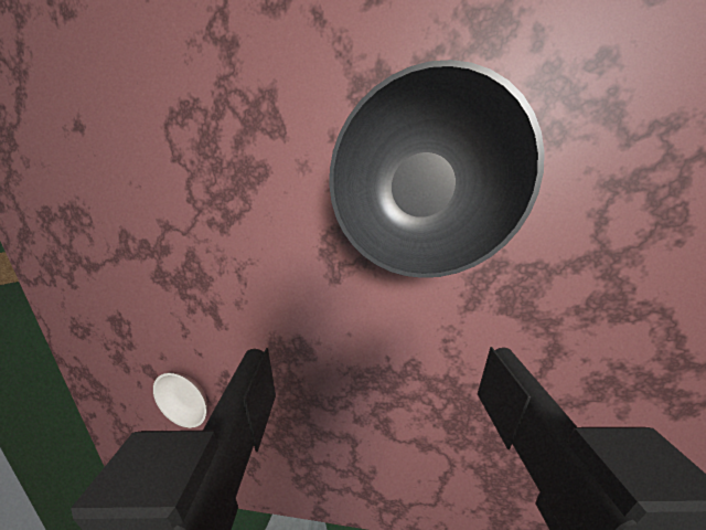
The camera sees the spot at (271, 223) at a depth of 9.3 inches.
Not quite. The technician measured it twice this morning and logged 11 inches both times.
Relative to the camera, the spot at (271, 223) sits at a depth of 11 inches.
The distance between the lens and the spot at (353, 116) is 7.1 inches.
